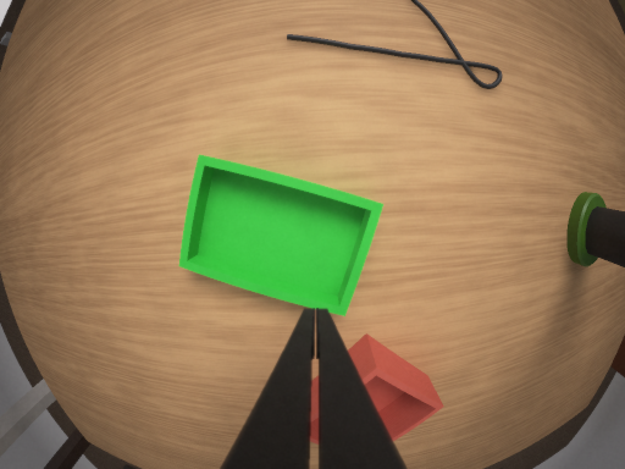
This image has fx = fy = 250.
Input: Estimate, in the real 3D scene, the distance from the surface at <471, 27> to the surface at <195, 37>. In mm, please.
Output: 258 millimetres
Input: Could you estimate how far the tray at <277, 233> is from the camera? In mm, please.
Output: 189 millimetres
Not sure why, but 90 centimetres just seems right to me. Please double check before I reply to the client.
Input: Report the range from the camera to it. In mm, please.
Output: 189 millimetres
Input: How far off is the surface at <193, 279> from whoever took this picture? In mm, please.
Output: 202 millimetres
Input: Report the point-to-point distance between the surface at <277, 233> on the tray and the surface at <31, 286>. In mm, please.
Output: 443 millimetres
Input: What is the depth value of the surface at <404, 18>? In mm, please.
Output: 153 millimetres
